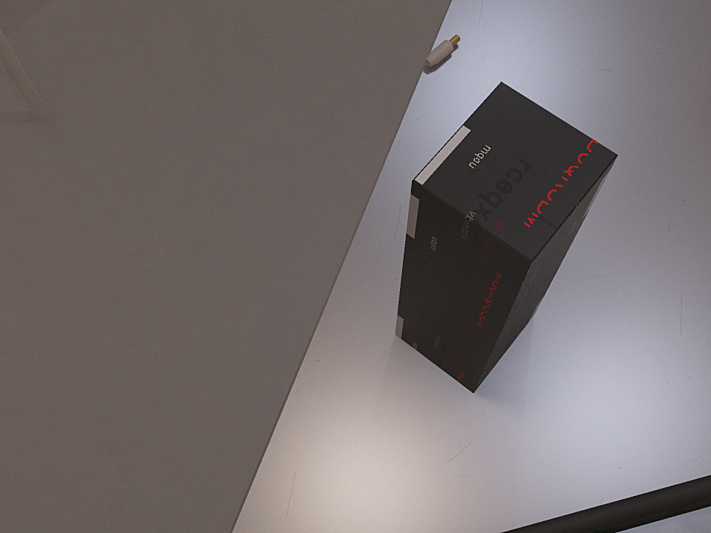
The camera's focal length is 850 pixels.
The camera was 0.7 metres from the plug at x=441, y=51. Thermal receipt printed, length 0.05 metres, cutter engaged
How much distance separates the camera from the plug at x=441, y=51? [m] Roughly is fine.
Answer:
0.7 metres
